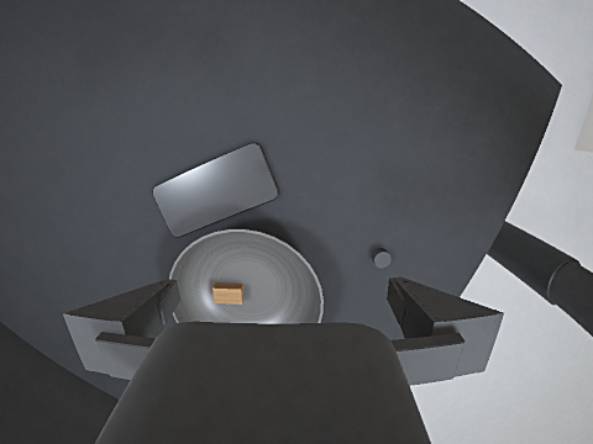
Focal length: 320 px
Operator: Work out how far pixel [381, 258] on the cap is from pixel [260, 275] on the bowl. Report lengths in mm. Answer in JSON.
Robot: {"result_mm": 158}
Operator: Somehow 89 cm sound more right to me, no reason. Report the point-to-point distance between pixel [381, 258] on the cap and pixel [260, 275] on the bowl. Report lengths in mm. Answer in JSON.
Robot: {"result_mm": 158}
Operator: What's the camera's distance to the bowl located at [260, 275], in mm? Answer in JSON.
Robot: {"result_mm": 416}
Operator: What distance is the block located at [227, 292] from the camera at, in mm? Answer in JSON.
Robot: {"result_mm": 404}
